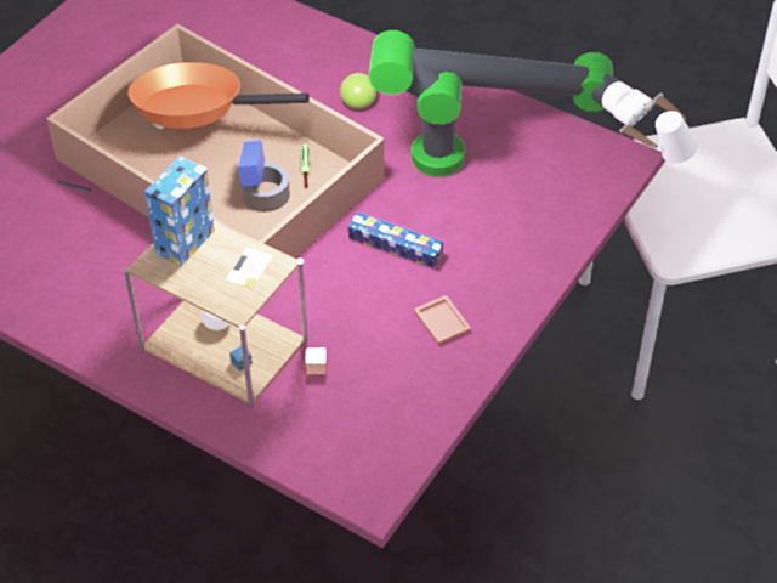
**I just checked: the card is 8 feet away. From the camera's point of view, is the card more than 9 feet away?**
no

